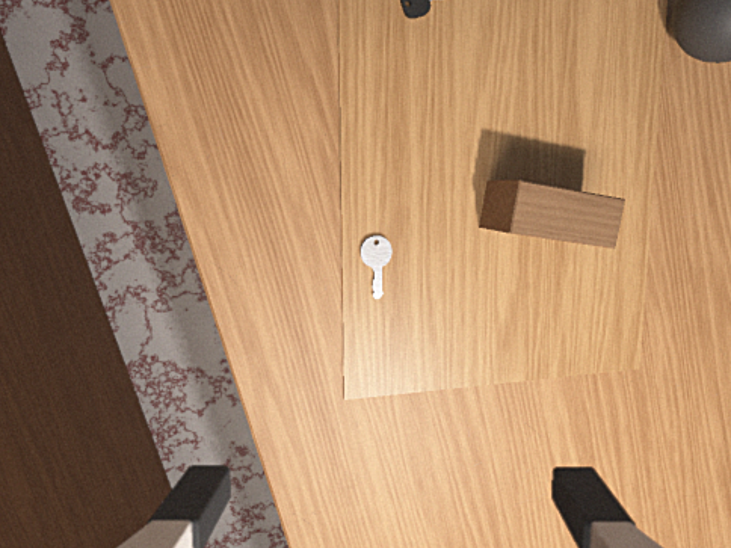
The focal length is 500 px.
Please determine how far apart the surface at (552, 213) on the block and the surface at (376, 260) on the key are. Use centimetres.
About 11.7 cm.
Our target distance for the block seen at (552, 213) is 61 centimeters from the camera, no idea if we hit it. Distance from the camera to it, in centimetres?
About 31 cm.
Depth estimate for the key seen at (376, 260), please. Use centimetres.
About 33.7 cm.
